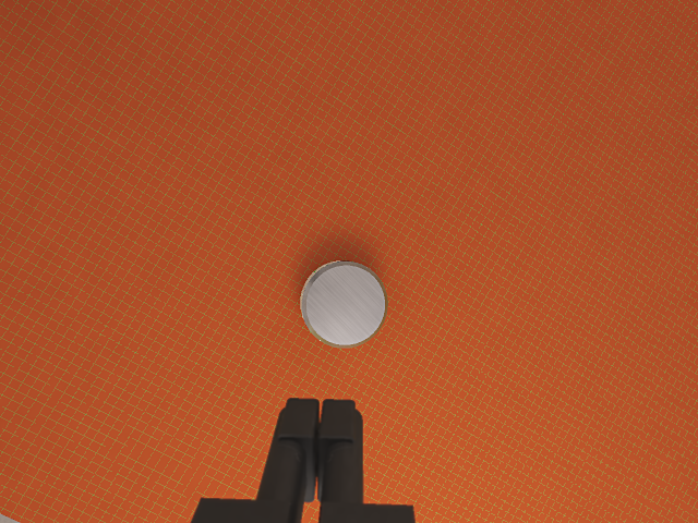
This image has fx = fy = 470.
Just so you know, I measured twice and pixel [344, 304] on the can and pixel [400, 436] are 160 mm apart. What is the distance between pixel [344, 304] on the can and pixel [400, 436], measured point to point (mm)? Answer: 160 mm
